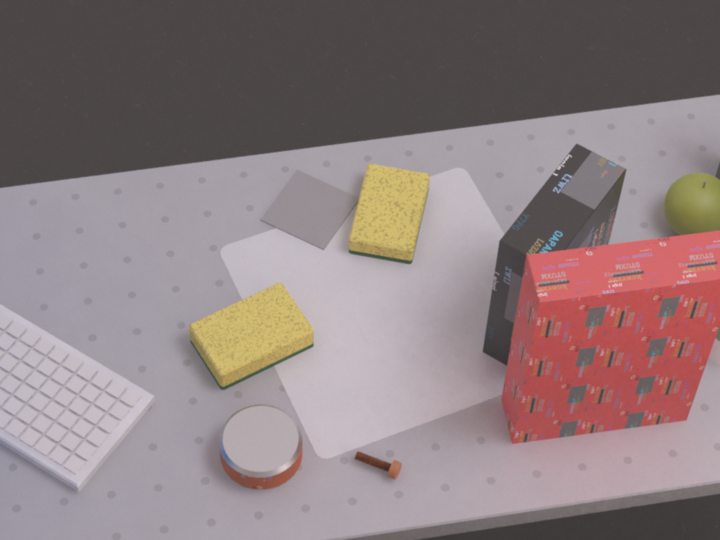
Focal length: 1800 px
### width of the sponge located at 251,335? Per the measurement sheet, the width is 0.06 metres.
0.06 metres.

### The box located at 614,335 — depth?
1.32 metres.

